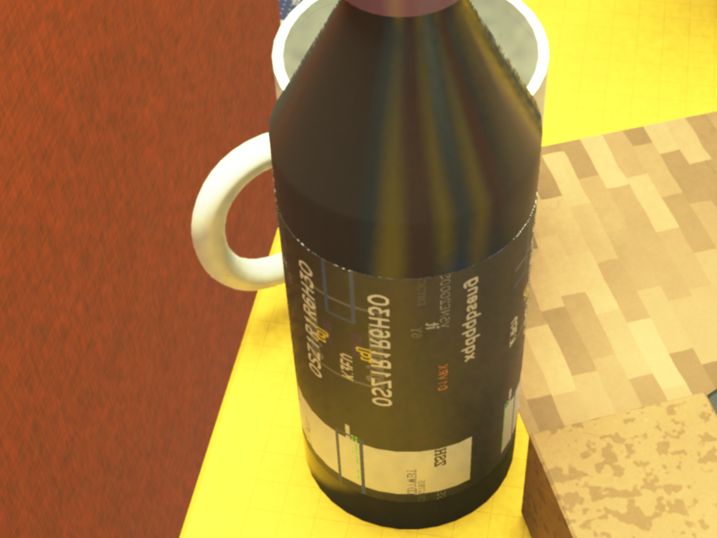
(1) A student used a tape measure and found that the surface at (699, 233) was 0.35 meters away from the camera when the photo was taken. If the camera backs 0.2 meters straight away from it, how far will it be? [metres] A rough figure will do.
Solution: 0.55
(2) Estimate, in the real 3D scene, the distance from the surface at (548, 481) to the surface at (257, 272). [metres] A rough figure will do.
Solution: 0.09
